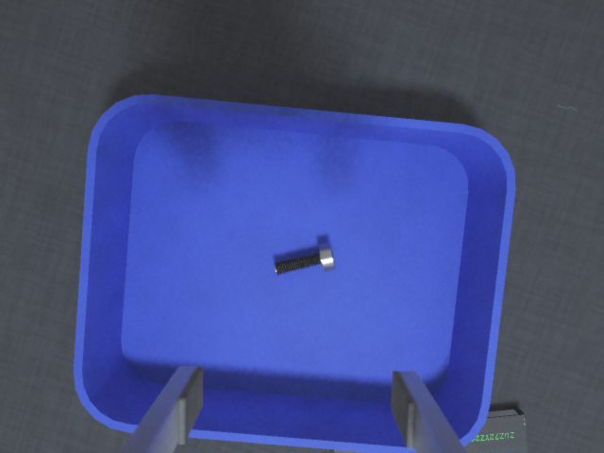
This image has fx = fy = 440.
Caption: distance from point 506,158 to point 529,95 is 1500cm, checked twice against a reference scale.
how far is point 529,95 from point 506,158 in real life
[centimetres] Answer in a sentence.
That 1500cm doesn't fit this picture. I'd estimate 8.7cm.

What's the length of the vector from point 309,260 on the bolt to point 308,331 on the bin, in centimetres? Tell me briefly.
About 5.3cm.

